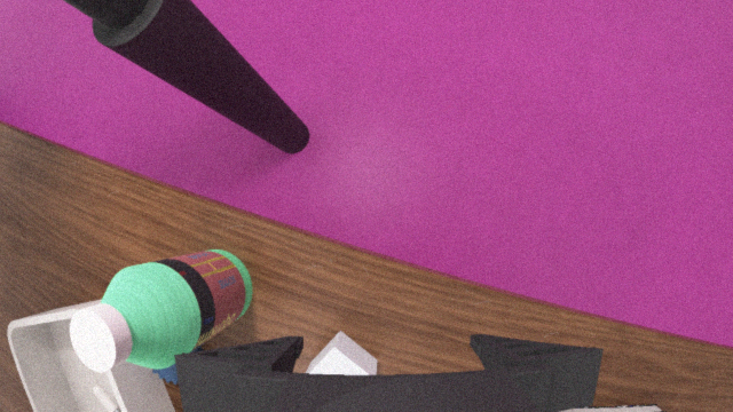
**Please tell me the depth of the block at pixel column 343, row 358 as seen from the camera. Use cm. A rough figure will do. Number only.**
23

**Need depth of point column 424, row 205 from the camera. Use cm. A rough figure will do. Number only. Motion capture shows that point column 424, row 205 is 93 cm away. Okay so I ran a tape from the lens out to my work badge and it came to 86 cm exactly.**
93

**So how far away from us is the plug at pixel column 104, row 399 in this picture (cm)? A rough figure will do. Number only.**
27

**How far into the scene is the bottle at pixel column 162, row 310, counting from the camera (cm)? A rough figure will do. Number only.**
16

